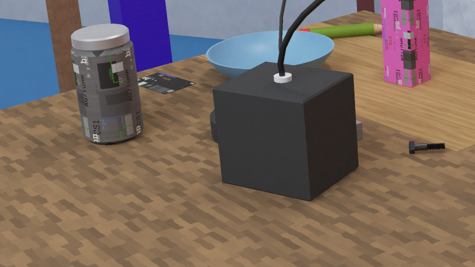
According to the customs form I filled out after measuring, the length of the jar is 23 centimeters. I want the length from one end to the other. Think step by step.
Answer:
Actual size = 23.0 cm, as given
So the length is 23.0 cm.
